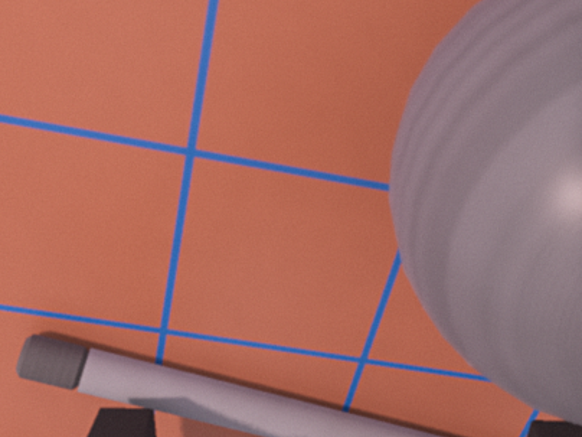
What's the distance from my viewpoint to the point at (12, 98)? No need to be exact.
11 cm
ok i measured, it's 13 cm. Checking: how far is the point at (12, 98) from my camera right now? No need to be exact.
13 cm
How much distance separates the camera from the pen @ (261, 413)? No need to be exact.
16 cm
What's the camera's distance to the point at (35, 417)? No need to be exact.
17 cm
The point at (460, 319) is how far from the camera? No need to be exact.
9 cm
